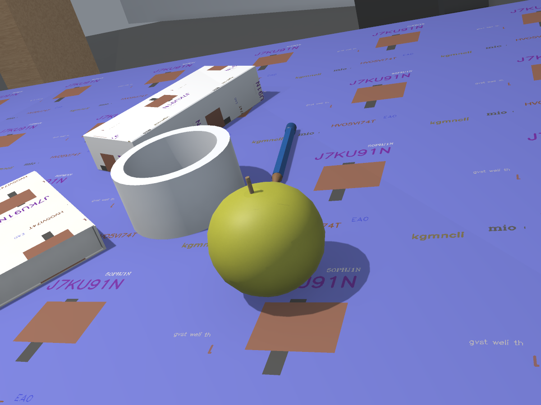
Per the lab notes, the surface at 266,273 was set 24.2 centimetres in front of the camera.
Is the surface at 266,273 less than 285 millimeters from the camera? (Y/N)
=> Y
